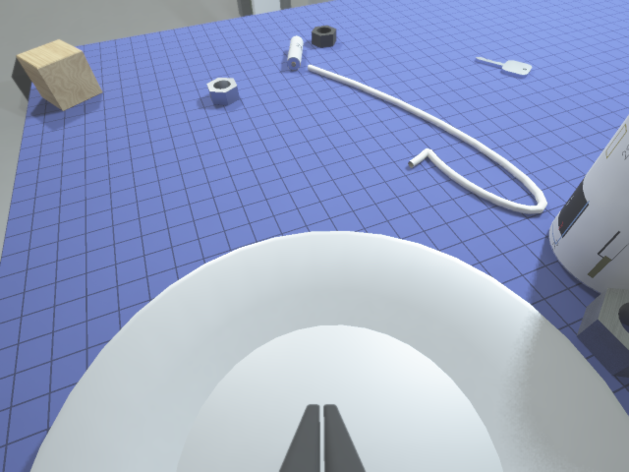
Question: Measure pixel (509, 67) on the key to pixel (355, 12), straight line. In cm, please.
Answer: About 21.8 centimetres

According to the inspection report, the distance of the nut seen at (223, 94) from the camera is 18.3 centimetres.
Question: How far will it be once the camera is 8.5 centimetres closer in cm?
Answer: 9.8 centimetres

